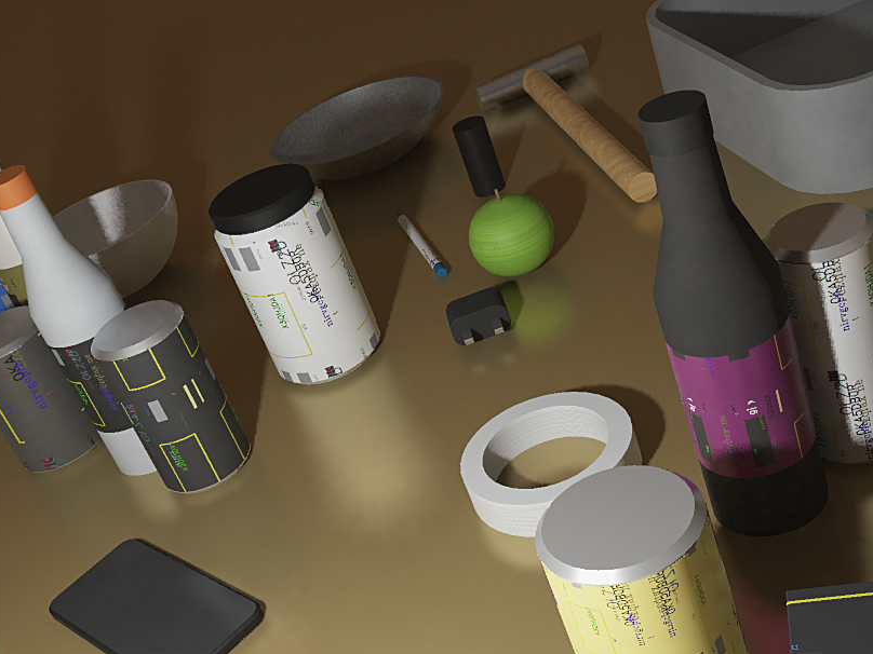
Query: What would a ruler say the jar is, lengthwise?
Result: About 15.9 centimeters.
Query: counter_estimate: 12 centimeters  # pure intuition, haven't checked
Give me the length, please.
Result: About 15.9 centimeters.
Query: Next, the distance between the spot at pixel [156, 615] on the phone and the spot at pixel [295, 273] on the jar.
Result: About 25.9 centimeters.
